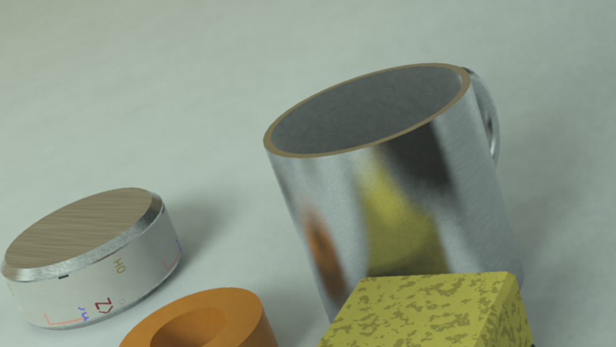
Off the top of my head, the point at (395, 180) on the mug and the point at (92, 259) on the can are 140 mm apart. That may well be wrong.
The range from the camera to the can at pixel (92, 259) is 435 mm.
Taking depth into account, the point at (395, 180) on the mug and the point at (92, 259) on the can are 175 mm apart.
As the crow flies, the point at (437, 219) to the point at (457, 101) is 41 mm.
